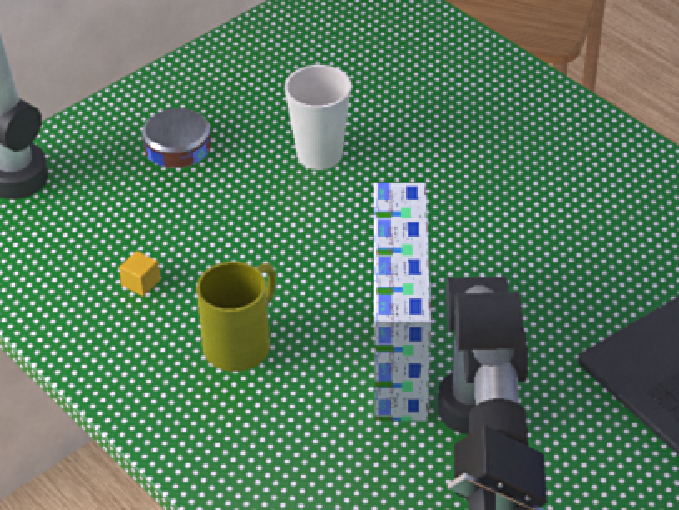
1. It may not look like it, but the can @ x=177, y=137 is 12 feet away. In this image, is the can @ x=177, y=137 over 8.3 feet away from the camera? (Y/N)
Y
